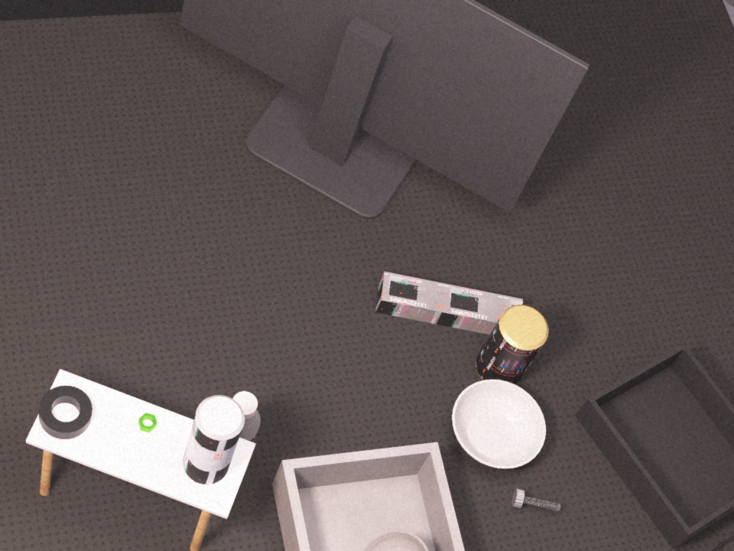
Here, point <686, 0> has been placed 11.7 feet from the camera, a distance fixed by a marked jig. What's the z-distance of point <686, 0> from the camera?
The answer is 11.7 feet.
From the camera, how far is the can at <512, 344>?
Depth: 9.3 feet.
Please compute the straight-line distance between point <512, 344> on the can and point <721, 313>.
1.8 feet
